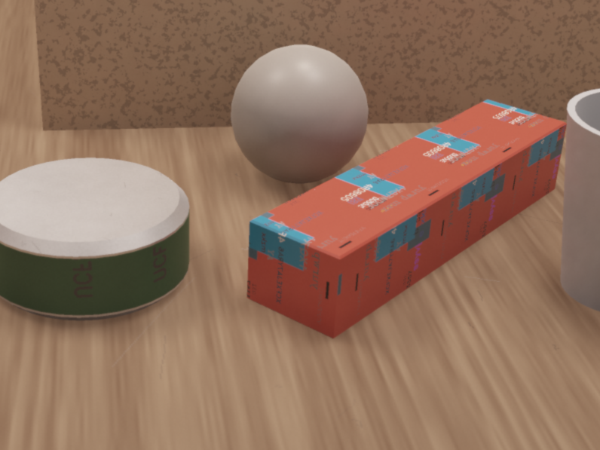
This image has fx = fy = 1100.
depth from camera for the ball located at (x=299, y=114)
19.8 inches.
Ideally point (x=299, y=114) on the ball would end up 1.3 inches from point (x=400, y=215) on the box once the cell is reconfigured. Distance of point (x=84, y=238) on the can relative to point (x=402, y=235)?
4.9 inches.
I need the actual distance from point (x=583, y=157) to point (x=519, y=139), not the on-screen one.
3.5 inches.
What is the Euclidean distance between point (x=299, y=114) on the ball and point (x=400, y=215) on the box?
3.5 inches.
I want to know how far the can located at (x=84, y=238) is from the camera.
16.2 inches.
